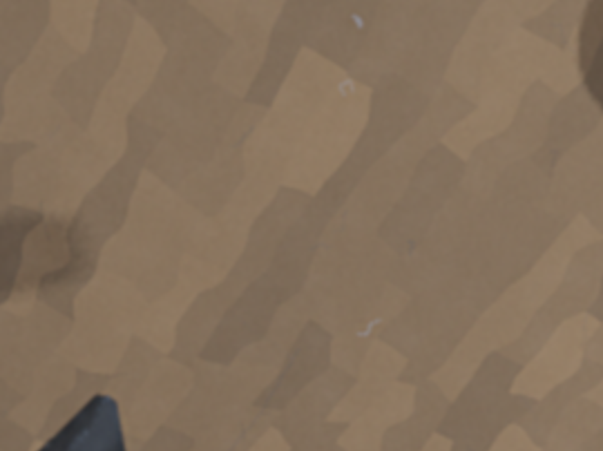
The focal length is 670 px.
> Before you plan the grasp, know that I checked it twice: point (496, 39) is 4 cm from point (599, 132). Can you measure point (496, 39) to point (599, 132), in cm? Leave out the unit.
4
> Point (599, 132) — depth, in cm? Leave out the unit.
18
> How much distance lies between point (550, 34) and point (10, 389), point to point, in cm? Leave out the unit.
21
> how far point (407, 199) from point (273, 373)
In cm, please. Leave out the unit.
8
